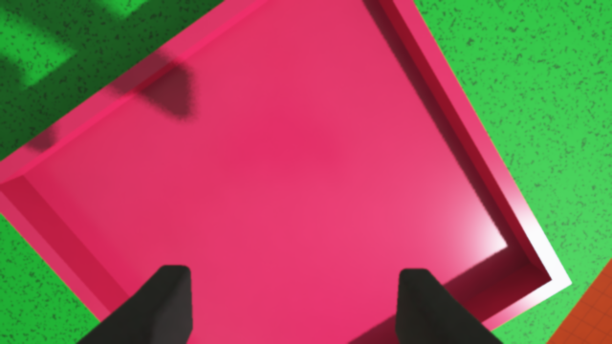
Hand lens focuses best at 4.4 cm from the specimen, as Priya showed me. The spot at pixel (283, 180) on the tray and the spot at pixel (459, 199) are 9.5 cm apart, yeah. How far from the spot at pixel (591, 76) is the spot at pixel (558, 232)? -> 8.6 cm.
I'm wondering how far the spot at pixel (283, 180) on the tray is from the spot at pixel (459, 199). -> 9.5 cm.
